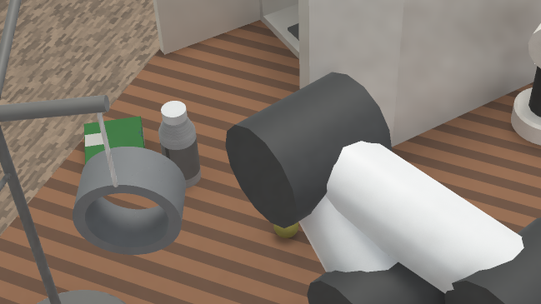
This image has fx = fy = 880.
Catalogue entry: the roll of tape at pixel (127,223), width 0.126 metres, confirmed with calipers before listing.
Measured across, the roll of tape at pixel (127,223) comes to 0.126 metres.
